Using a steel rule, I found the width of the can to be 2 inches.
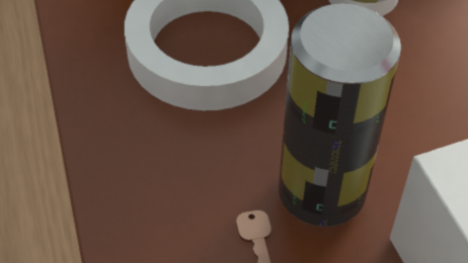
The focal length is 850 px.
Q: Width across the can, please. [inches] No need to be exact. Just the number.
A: 2
